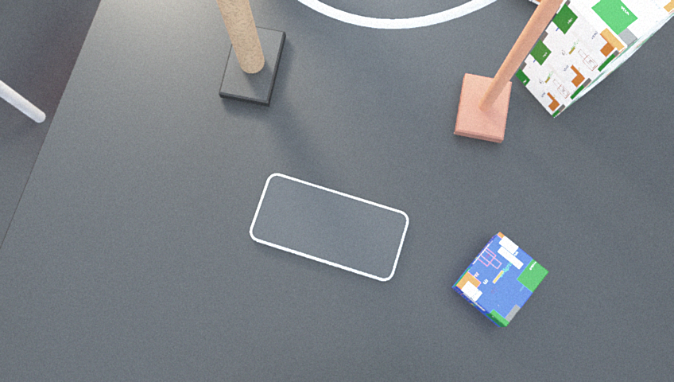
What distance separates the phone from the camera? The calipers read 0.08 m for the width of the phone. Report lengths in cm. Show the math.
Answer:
True size ≈ 8.0 cm (your figure)
Endpoints: (319, 260), (340, 192)
Size in pixels = √((340 − 319)² + (260 − 192)²) = 71 px
Focal length ≈ 620 px
Distance from the camera = focal length × true size ÷ size in pixels = 620 × 8.0 ÷ 71 = 69.9 cm
